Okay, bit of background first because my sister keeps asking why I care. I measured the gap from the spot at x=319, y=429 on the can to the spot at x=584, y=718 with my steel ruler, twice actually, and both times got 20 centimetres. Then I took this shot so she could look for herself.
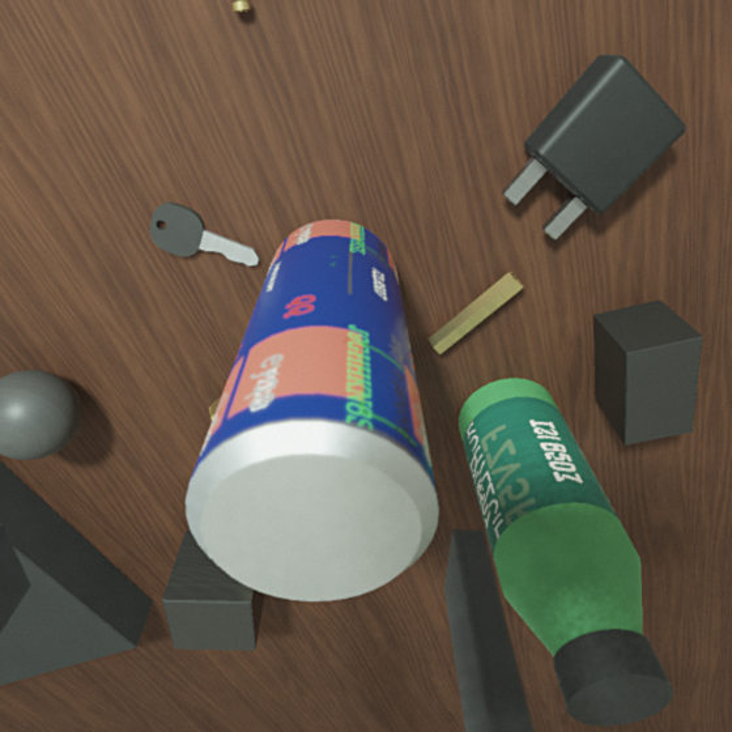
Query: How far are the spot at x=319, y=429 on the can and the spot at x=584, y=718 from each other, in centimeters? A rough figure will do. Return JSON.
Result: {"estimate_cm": 20}
